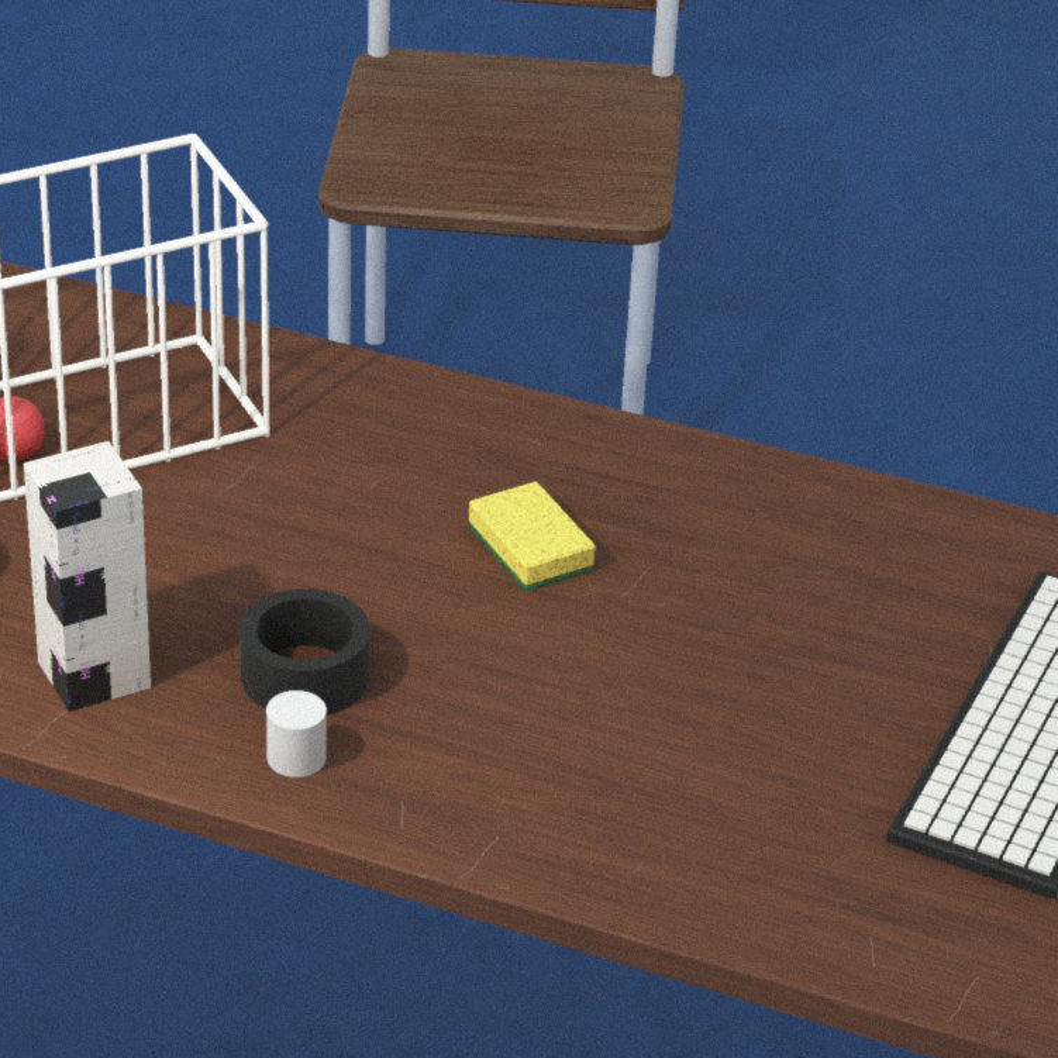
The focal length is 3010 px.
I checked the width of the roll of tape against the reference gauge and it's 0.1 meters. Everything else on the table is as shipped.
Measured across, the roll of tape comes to 0.1 meters.
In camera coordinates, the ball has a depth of 2.6 meters.
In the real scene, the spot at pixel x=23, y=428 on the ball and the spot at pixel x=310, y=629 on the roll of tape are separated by 0.3 meters, point to point.
